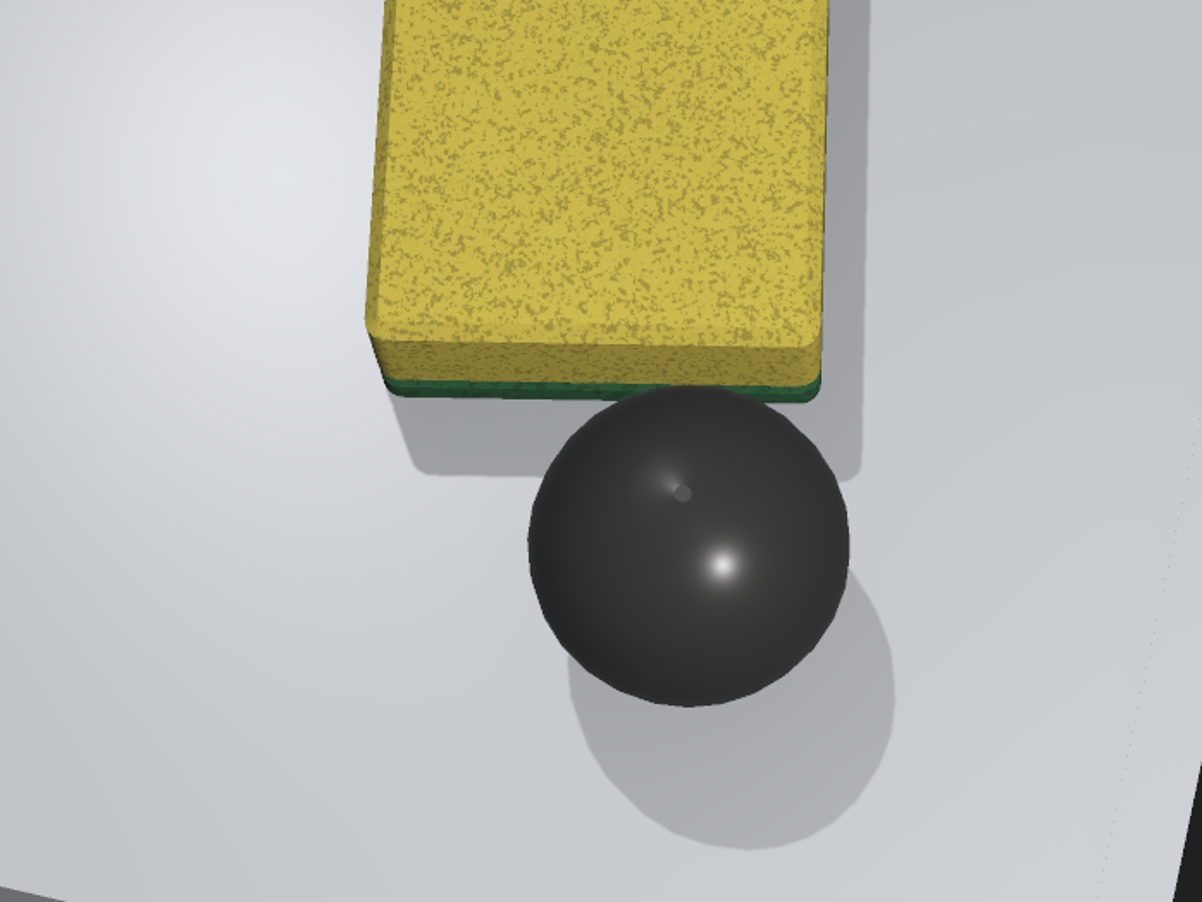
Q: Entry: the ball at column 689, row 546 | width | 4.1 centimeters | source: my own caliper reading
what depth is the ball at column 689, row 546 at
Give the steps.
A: Actual span ≈ 4.1 cm (given)
Endpoints: (575, 433), (802, 660)
Apparent span = sqrt((802 - 575)^2 + (660 - 433)^2) = 321 px
Focal length ≈ 3790 px
Distance from the camera = focal length * actual span / apparent span = 3790 * 4.1 / 321 = 48.4 cm
